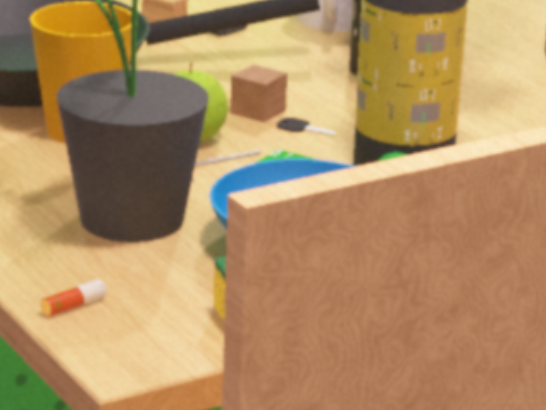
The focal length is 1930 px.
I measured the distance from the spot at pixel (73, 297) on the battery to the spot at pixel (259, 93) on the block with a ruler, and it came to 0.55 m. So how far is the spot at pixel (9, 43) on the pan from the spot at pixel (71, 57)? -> 0.38 m.
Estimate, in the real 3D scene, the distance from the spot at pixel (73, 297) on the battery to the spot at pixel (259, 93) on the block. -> 0.55 m.
